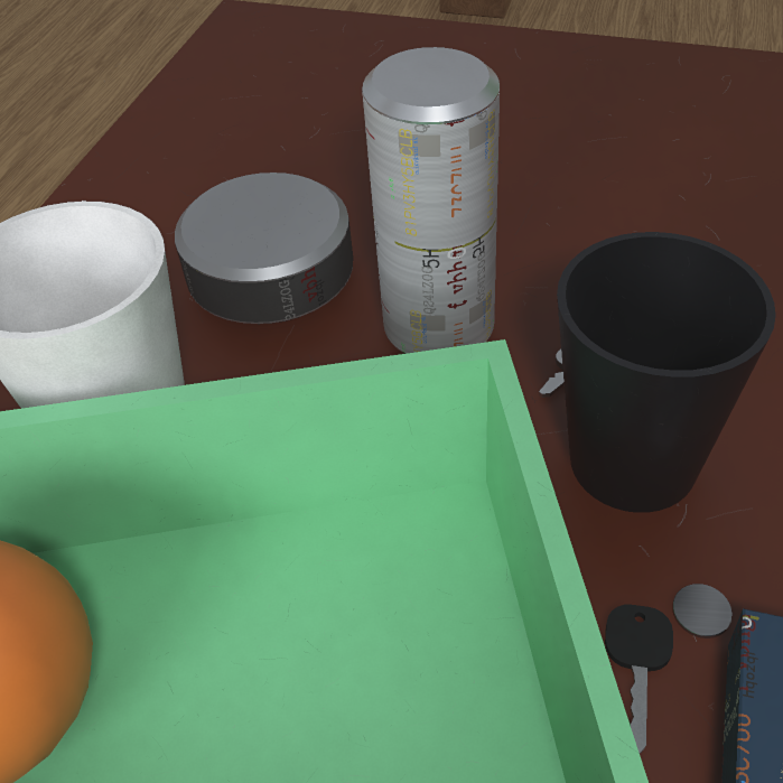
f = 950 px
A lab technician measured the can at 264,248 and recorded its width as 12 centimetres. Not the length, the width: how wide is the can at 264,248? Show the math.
True size ≈ 12.0 cm (your figure)
Answer: 12.0 cm
